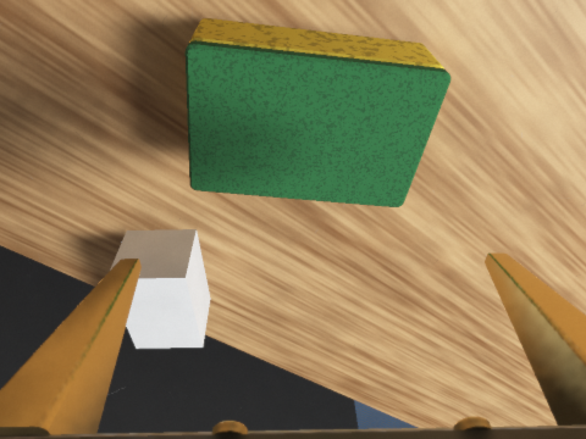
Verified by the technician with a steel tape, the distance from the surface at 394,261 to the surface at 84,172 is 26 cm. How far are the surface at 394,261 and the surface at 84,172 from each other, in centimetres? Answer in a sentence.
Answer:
You said it's 26 cm.
